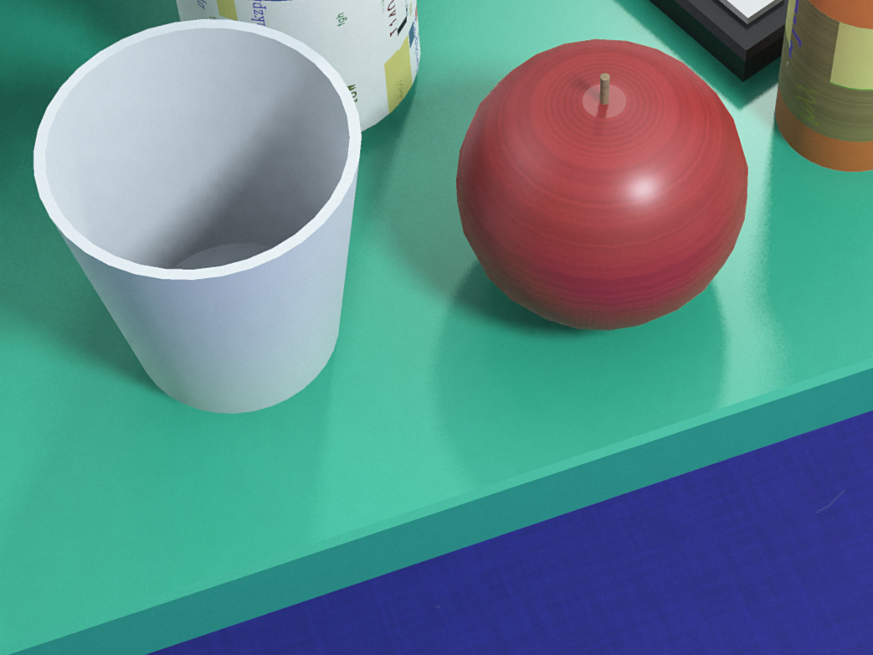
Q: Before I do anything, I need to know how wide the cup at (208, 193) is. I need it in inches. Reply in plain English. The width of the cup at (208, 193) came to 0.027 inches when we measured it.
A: Roughly 3.2 inches. The 0.027 inches figure must have the wrong number or unit.
